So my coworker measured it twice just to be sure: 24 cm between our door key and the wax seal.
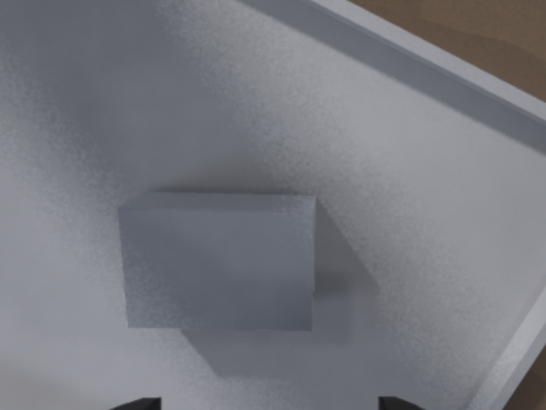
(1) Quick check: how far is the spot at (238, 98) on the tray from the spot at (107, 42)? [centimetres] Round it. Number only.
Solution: 5
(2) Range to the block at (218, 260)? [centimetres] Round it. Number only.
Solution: 15
